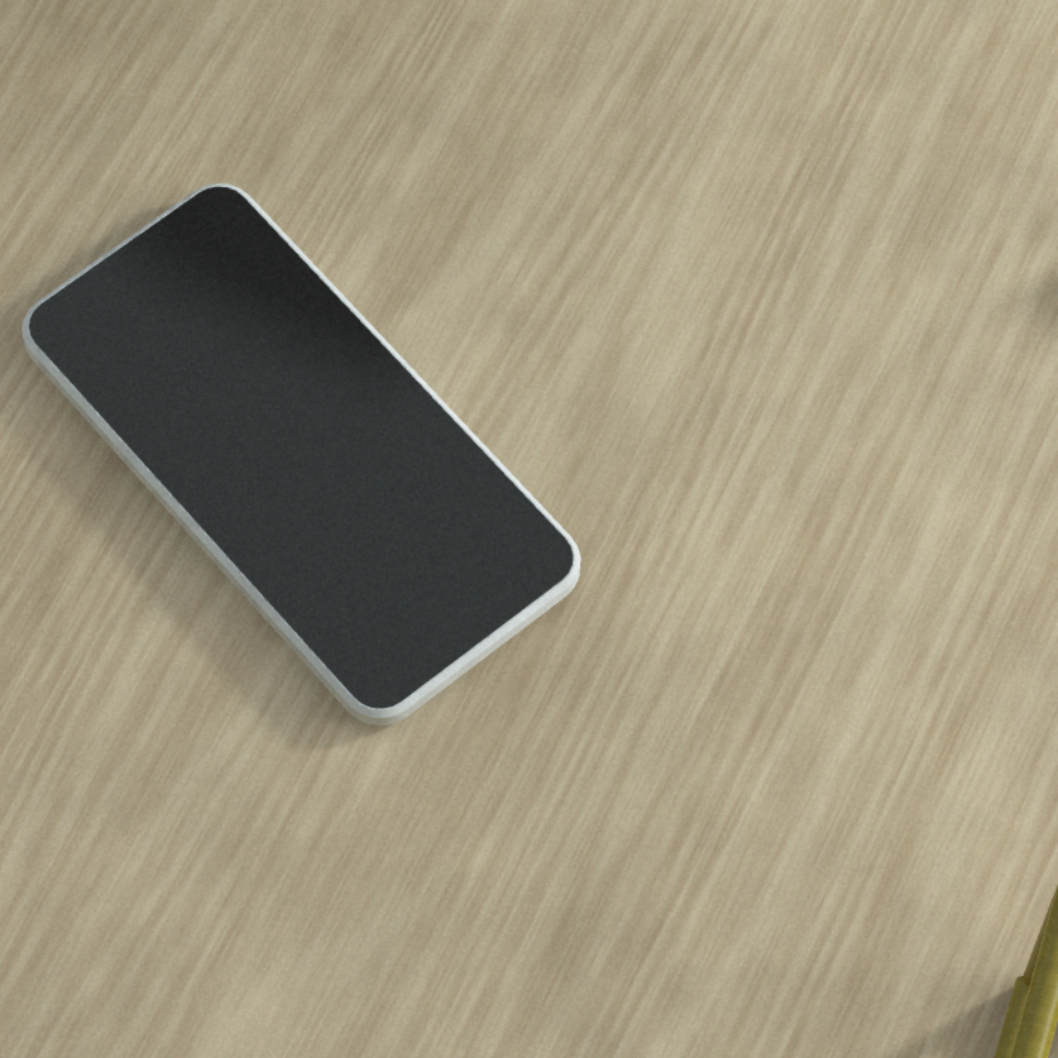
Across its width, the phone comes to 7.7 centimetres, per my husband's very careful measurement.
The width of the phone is 7.7 centimetres.
